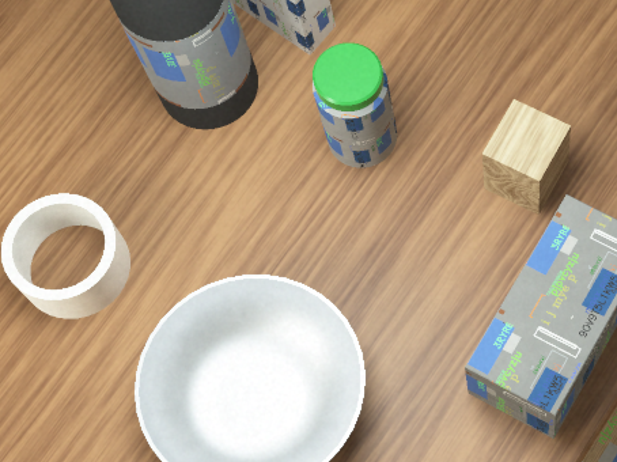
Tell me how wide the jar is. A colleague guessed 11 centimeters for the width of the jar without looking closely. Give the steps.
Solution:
Distance from the camera ≈ 118.6 cm
Opposite edges: (320, 113), (388, 96)
Size in the image = sqrt((388 - 320)^2 + (113 - 96)^2) = 70 px
Focal length ≈ 1480 px
Real size = distance from the camera * size in the image / focal length = 118.6 * 70 / 1480 = 5.6 cm
